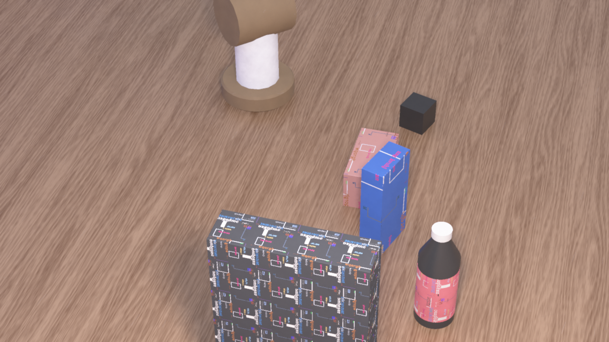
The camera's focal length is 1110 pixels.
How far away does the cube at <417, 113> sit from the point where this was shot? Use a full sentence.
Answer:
The z-distance from the camera to the cube at <417, 113> is 2.03 m.
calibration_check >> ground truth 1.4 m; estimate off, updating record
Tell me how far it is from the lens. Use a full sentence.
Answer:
The depth at the cube at <417, 113> is 1.4 m.
